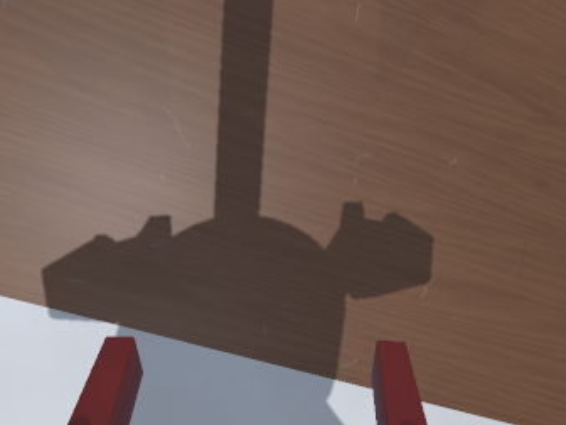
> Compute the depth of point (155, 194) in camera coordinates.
Roughly 20.7 cm
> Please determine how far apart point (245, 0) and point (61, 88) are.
Roughly 7 cm
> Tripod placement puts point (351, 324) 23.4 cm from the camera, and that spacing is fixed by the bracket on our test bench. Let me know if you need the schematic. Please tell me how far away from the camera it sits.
23.4 cm
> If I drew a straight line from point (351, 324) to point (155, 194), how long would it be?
Roughly 9.6 cm
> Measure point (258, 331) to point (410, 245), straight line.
Roughly 7.1 cm
